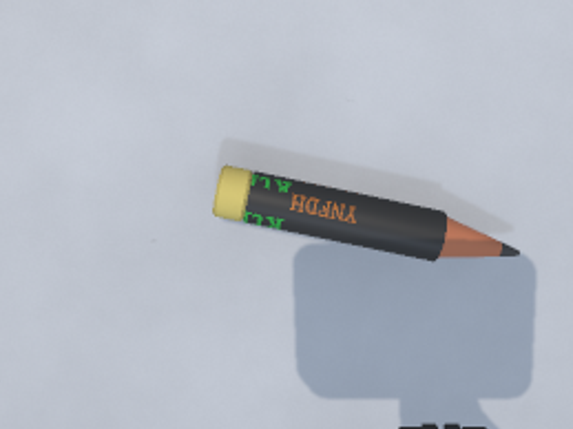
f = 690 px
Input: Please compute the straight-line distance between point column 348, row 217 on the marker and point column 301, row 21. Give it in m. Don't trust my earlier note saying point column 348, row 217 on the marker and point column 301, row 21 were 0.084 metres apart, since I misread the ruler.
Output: ~0.06 metres
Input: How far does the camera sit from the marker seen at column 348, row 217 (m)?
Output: ~0.204 metres
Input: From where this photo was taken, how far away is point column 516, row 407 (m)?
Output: ~0.237 metres
